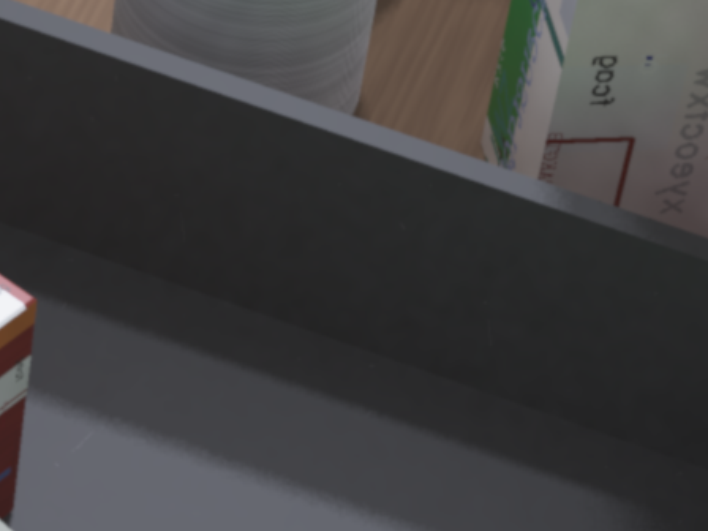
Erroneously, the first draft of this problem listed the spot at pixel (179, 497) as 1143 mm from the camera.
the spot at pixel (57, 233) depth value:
1152 mm
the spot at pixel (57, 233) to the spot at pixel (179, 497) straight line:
97 mm
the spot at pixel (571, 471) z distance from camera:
1119 mm
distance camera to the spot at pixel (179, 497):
1094 mm
